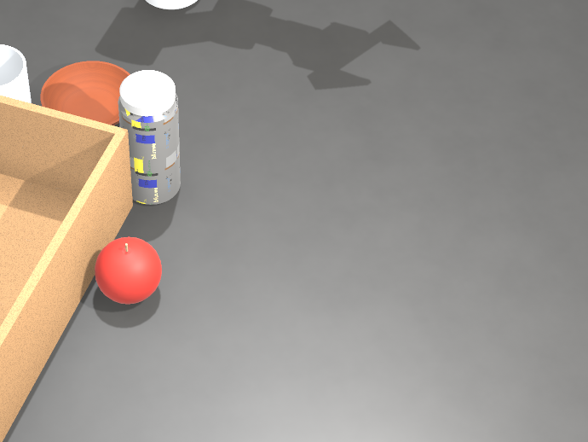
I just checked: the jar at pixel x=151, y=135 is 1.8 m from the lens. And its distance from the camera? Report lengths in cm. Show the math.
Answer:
Distance from the camera = 180.0 cm (given)
Answer: 180.0 cm
